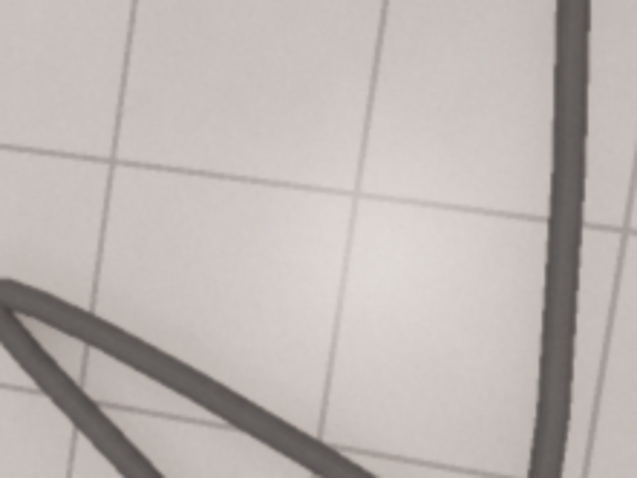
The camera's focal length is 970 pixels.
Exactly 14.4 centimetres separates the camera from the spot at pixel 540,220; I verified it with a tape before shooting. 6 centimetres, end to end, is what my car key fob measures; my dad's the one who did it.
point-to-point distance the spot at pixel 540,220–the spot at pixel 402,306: 2.3 centimetres
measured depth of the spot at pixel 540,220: 14.4 centimetres
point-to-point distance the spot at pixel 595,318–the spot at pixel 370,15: 5.4 centimetres
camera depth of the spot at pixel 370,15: 14.6 centimetres
